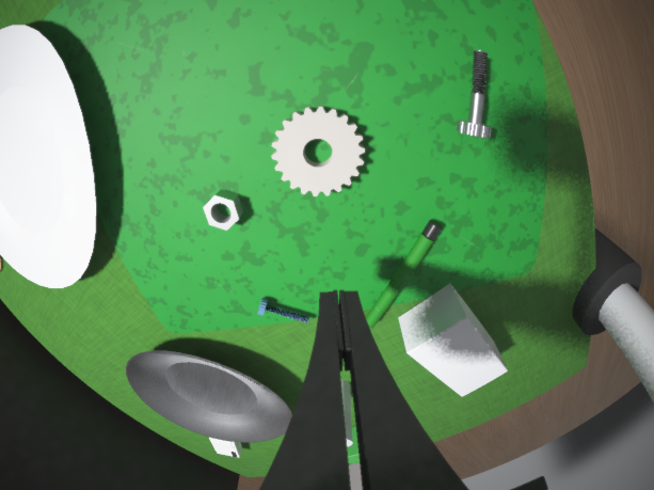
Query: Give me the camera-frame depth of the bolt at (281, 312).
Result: Along the camera's viewing axis, the bolt at (281, 312) is 0.199 meters out.
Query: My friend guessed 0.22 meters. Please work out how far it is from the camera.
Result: The camera depth at the bolt at (281, 312) is 0.199 meters.
